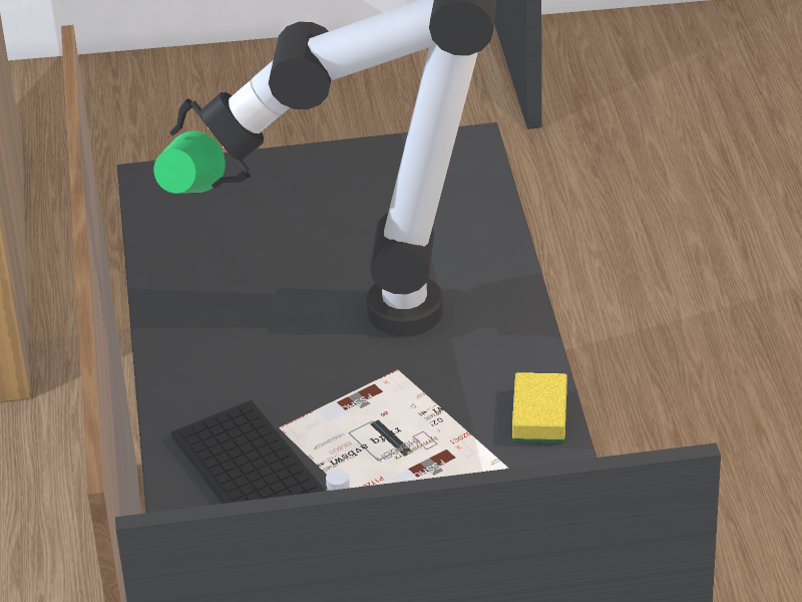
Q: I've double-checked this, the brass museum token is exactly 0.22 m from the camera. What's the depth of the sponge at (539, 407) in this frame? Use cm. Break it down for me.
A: True span: about 7.4 cm
Edge pixels: (514, 407), (566, 408)
Apparent span = sqrt((566 - 514)^2 + (408 - 407)^2) = 52 px
Focal length: about 2470 px
Distance = focal length * true span / apparent span = 2470 * 7.4 / 52 = 351.5 cm
